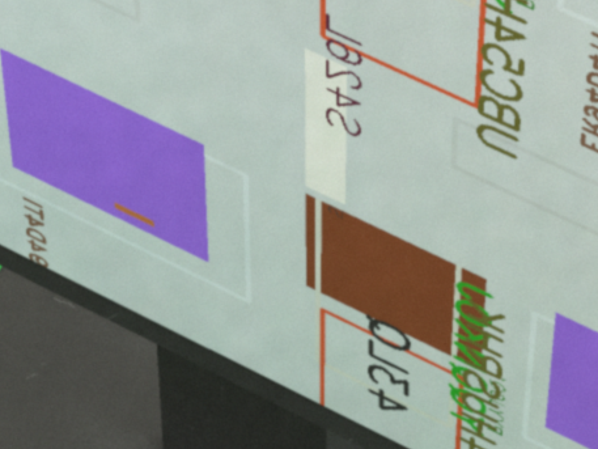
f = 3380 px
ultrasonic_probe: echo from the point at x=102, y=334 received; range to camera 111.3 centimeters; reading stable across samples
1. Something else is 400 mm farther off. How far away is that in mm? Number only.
1513
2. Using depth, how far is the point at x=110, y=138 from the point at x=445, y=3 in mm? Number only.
155
